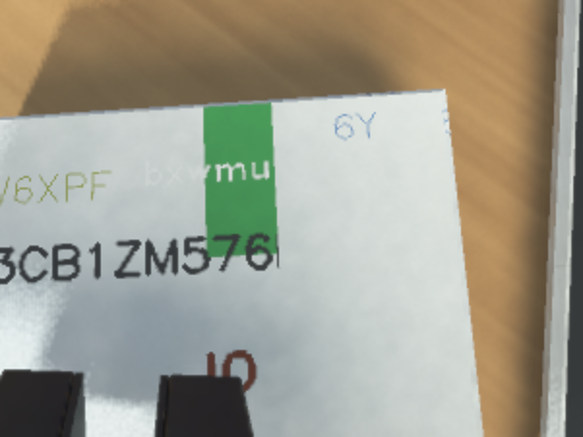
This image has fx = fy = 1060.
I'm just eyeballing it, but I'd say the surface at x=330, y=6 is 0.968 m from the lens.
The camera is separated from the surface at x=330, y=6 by 0.173 m.
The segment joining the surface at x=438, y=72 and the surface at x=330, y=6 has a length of 0.021 m.
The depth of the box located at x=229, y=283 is 0.137 m.
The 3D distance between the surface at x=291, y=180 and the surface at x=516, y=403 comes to 0.046 m.
